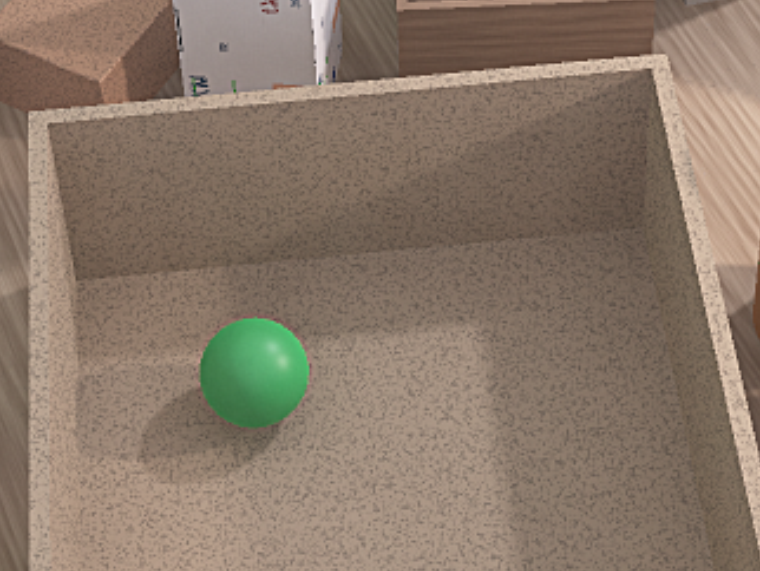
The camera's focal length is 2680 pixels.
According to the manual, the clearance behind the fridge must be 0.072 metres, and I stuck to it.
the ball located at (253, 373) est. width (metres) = 0.05
